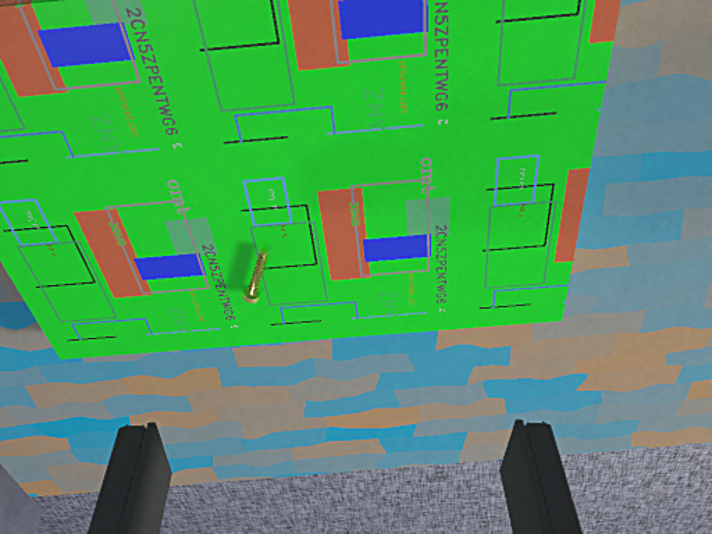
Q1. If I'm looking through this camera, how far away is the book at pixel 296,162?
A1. 18.1 cm

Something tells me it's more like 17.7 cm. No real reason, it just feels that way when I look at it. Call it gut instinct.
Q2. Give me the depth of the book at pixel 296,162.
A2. 18.1 cm

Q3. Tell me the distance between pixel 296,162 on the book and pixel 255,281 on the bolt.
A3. 4.5 cm

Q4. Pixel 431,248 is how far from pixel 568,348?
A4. 8.8 cm

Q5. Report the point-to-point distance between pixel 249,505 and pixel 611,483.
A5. 90 cm

